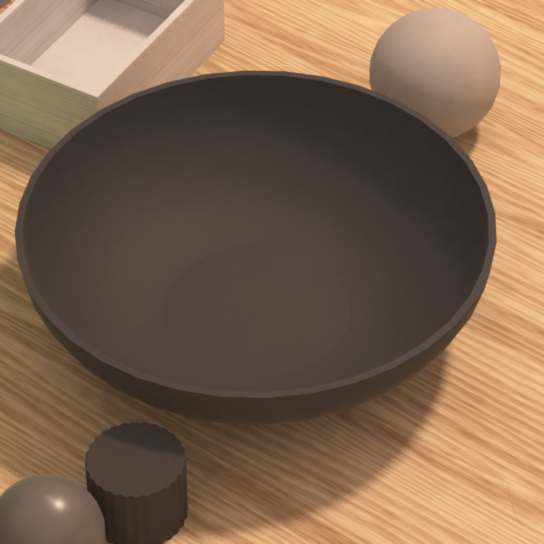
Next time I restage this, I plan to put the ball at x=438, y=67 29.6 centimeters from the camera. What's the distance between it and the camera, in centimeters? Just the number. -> 103.6
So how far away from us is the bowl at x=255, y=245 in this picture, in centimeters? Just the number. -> 102.3
